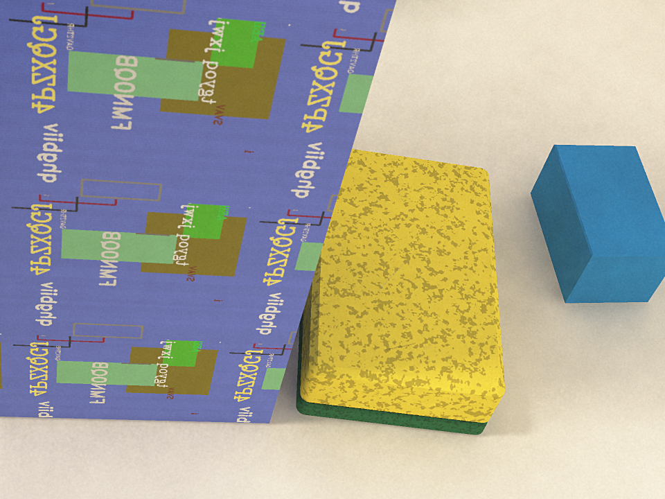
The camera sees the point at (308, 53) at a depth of 0.24 m.
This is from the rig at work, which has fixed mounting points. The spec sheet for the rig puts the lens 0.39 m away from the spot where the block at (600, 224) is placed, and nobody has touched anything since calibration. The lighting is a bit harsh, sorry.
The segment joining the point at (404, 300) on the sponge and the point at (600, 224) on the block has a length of 0.07 m.
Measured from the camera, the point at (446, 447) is 0.36 m away.
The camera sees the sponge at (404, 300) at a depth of 0.36 m.
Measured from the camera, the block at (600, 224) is 0.39 m away.
